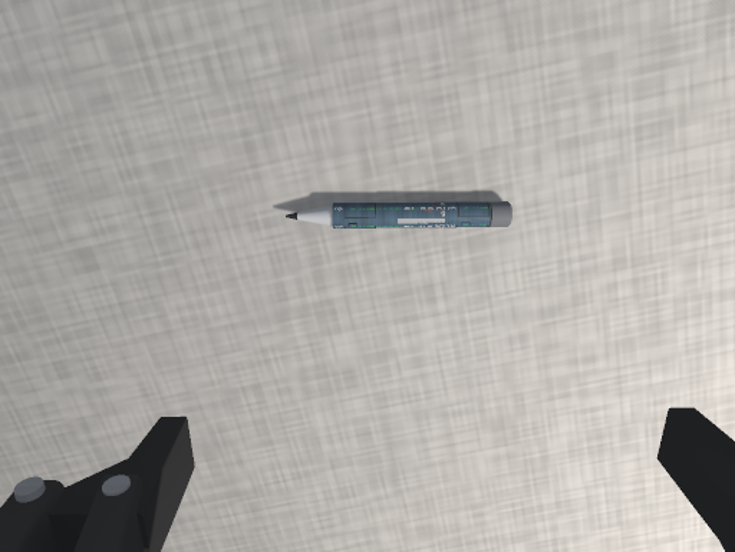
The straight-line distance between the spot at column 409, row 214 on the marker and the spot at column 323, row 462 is 16.3 centimeters.
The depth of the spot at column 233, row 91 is 26.2 centimeters.
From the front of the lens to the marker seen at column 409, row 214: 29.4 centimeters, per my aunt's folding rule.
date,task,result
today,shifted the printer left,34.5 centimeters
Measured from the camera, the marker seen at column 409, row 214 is 29.4 centimeters away.
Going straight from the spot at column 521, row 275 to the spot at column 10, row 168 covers 28.8 centimeters.
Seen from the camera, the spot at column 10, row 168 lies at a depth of 29.5 centimeters.
